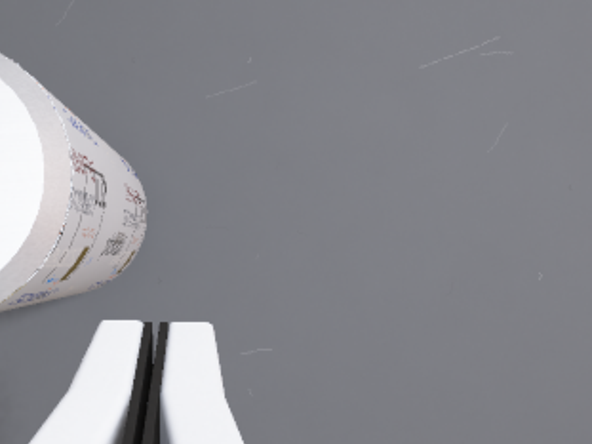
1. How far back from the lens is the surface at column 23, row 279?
I'd estimate 5.5 in.
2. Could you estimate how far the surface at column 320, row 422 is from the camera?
Close to 10.7 in.
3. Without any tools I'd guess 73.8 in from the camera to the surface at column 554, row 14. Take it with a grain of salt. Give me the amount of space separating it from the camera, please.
Depth: 11.2 in.
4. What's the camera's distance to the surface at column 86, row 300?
10.5 in from the camera.
